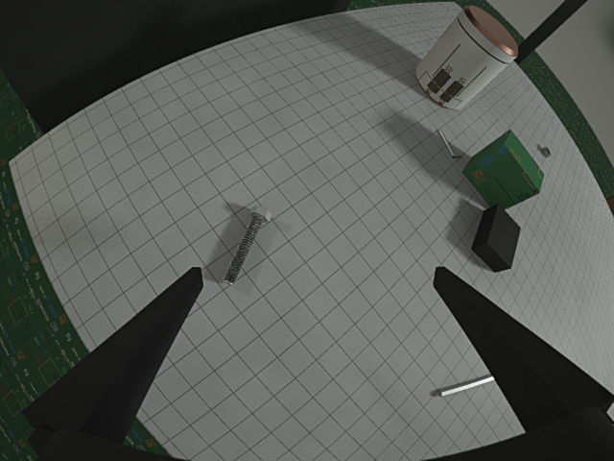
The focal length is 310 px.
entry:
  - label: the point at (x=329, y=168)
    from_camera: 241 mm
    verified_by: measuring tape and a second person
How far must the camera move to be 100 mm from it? 141 mm
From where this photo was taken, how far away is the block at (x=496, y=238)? 245 mm
